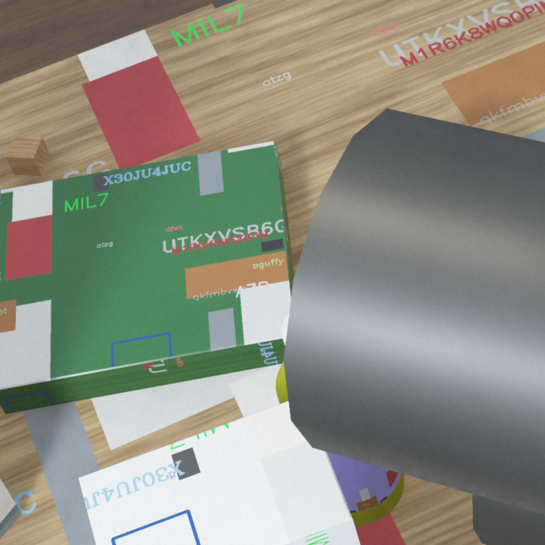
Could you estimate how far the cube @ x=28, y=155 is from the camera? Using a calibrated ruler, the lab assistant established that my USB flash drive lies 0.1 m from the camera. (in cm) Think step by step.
Real size ≈ 2.6 cm
Edges: (7, 154), (48, 156)
Size in pixels = sqrt((48 - 7)^2 + (156 - 154)^2) = 41 px
Focal length ≈ 1590 px
Distance from the camera = focal length * real size / size in pixels = 1590 * 2.6 / 41 = 100.8 cm
